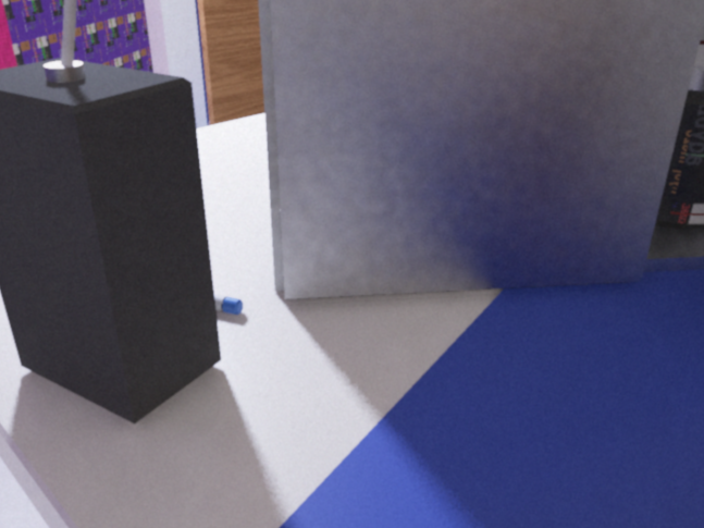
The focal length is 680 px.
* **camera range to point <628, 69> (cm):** 32
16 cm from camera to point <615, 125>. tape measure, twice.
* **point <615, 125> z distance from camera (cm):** 16
